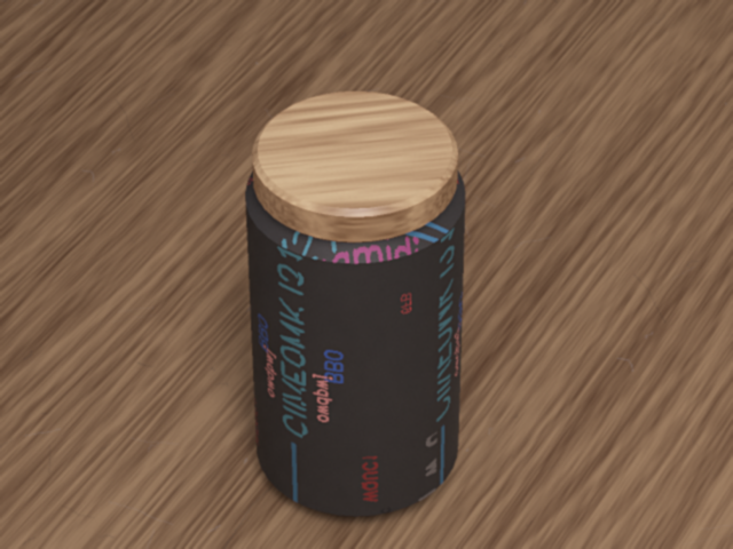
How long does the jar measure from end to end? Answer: Approximately 6.3 inches
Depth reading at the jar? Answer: Approximately 33.7 inches
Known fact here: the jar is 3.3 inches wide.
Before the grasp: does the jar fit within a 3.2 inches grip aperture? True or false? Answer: False
